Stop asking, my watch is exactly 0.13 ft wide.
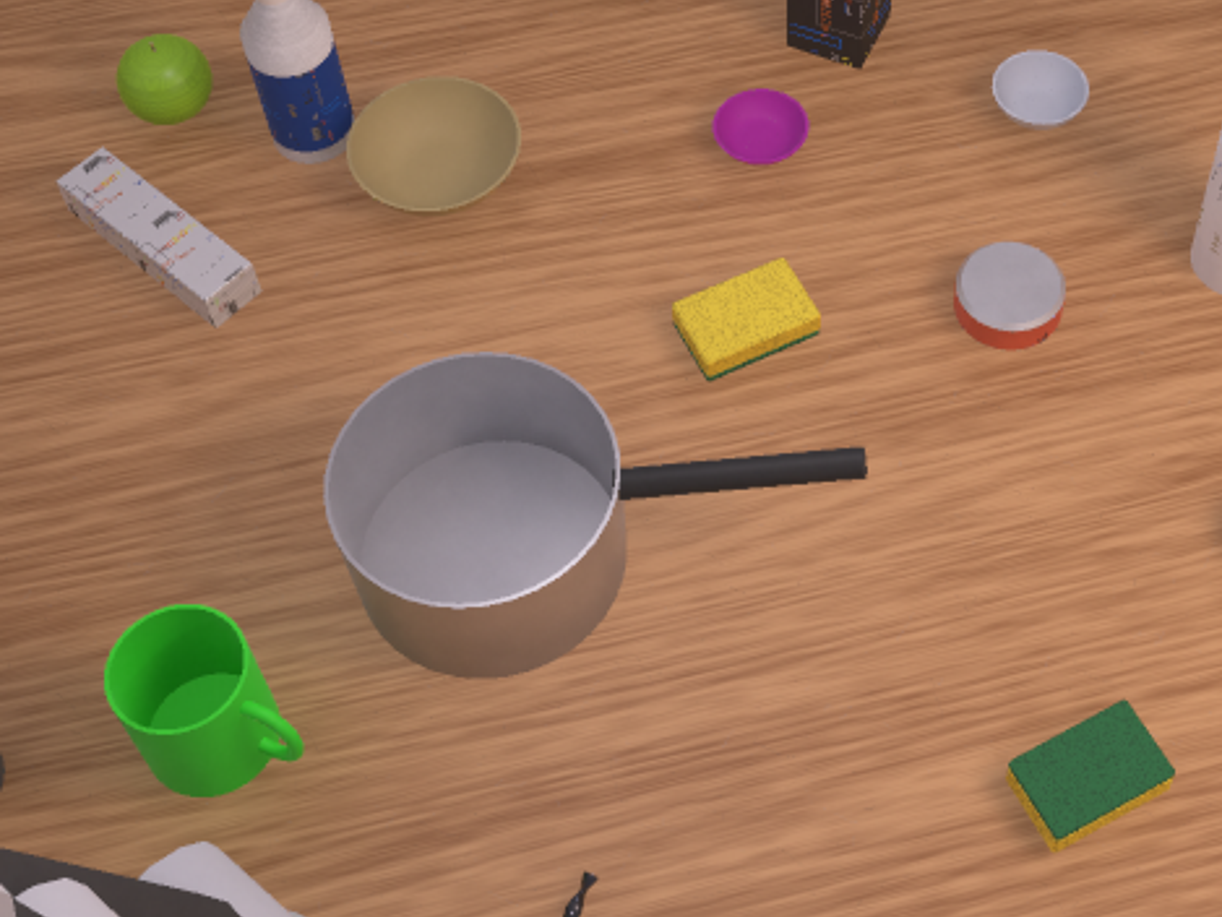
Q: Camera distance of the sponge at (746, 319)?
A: about 5.3 ft
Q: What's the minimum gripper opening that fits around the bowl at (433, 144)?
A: about 0.5 ft
